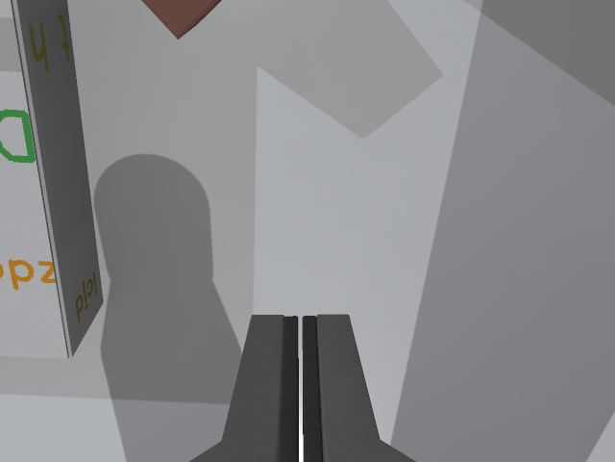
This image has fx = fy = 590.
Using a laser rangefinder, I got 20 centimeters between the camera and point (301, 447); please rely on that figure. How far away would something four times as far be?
80 centimeters
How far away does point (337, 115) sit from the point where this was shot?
15 centimeters
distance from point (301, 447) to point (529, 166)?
12 centimeters
